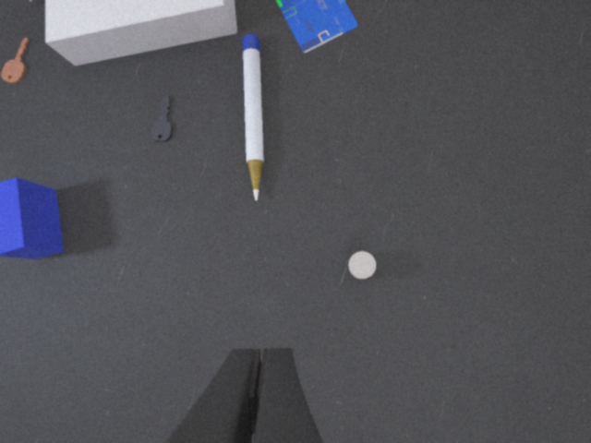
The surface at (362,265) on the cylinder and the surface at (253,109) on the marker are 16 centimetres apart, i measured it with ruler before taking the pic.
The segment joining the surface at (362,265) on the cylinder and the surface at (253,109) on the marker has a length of 16 centimetres.
